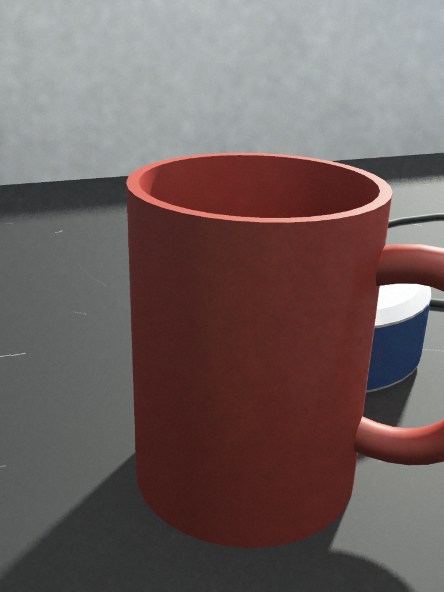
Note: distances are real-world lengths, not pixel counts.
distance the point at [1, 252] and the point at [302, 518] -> About 25.5 centimetres apart.
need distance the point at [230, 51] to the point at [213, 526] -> About 42.8 centimetres.
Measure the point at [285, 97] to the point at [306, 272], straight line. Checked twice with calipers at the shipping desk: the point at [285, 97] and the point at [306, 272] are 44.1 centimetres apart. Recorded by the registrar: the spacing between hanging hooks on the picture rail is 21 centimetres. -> It comes to 44.1 centimetres.
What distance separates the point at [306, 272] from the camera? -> The camera is 14.7 centimetres from the point at [306, 272].
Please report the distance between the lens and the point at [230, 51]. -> 52.4 centimetres from the camera.
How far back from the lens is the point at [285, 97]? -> That's 55.7 centimetres.
